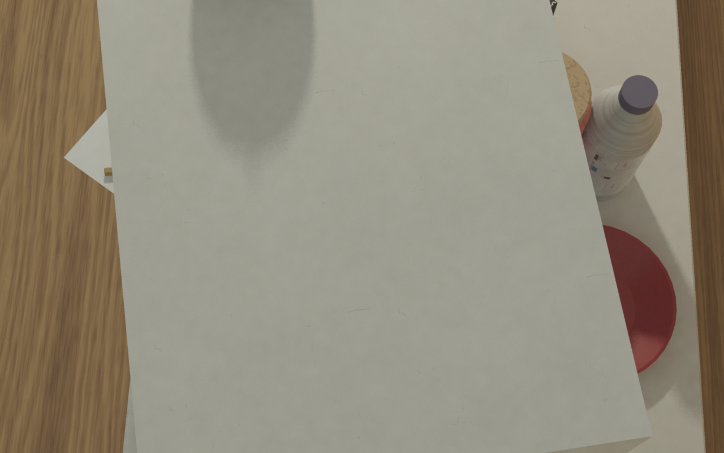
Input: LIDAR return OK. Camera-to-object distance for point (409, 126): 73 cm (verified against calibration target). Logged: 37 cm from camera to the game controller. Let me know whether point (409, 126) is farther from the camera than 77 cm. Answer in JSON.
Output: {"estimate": false}
